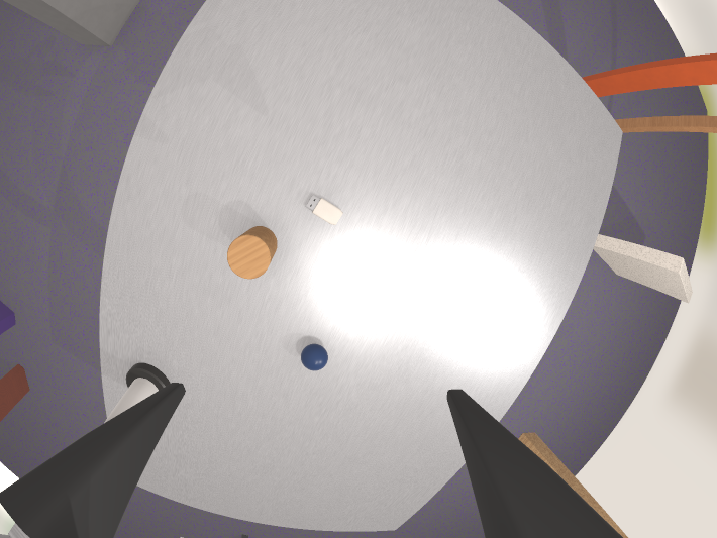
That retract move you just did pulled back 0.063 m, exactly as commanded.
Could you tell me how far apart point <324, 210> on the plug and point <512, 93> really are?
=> 0.367 m
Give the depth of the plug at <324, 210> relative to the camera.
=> 0.351 m
